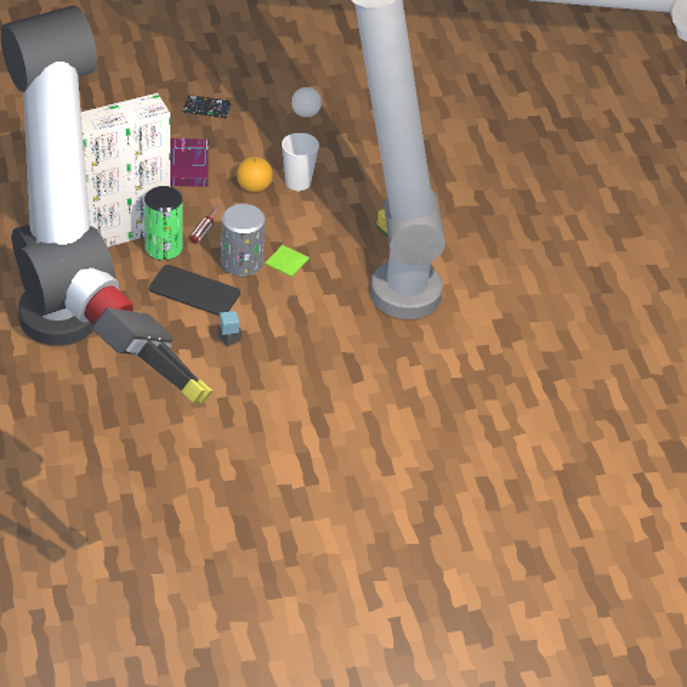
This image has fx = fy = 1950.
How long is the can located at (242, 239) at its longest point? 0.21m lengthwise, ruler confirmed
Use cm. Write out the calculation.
Actual span = 21.0 cm (given)
There's nothing to calculate: the length is 21.0 cm.
